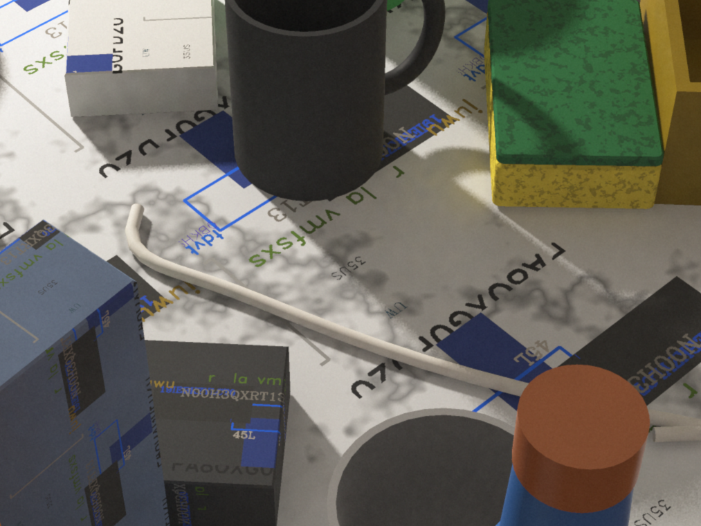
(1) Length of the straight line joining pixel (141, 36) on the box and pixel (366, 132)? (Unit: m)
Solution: My estimate is 0.129 metres.
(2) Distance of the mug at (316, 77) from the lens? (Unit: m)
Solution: I'd estimate 0.693 metres.
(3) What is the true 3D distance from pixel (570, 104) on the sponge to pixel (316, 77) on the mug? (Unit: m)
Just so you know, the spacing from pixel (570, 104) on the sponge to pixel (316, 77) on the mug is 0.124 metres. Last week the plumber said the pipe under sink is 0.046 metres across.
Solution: Straight line: 0.124 metres.
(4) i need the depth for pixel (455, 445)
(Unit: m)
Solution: 0.567 metres from the camera.
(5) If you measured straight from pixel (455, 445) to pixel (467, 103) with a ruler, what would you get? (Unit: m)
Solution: 0.263 metres
